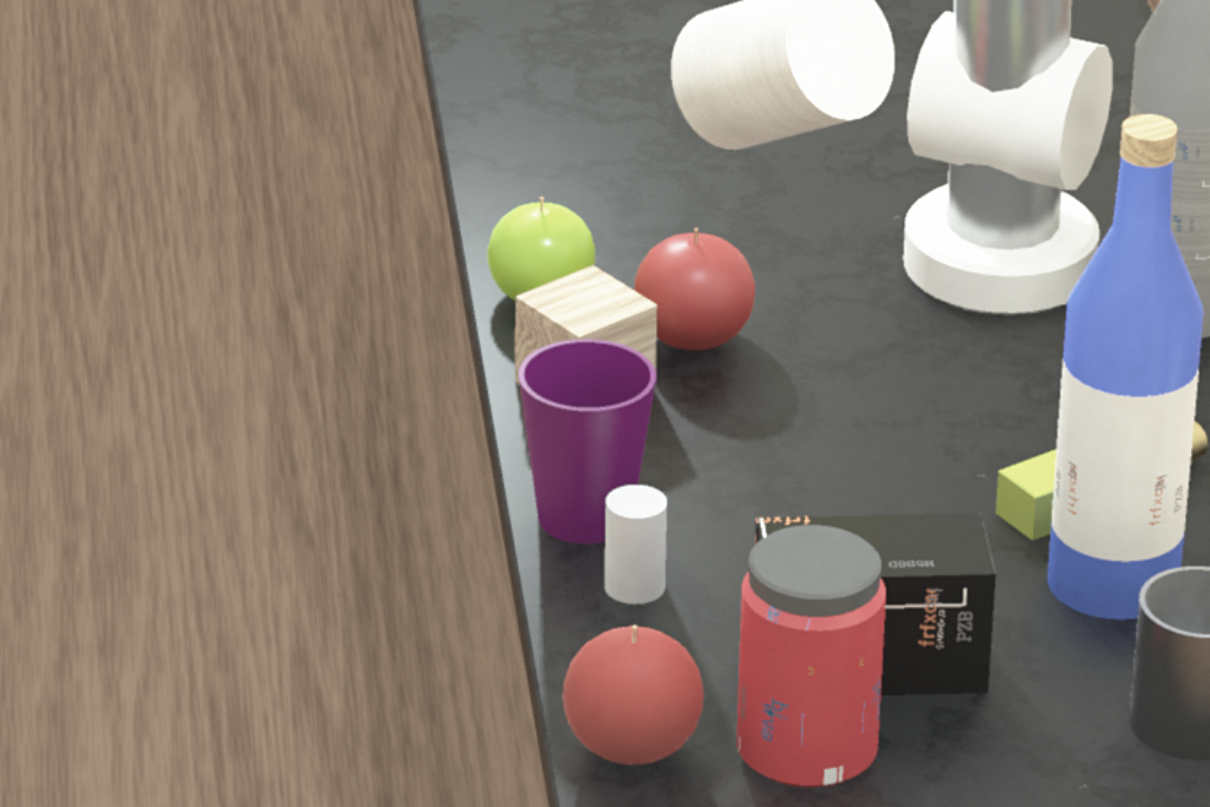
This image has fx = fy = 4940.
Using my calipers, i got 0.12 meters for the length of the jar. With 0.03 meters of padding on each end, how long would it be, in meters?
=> That would be 0.18 meters.
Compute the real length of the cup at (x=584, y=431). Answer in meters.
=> 0.1 meters.
